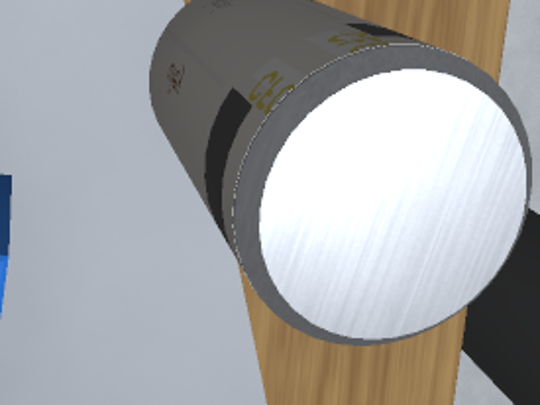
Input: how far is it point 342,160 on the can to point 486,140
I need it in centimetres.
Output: approx 3.1 cm
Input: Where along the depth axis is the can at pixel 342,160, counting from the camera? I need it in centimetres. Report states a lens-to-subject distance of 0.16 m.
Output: 16 cm from the camera.
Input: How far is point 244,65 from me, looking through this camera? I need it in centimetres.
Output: 18.3 cm from the camera.
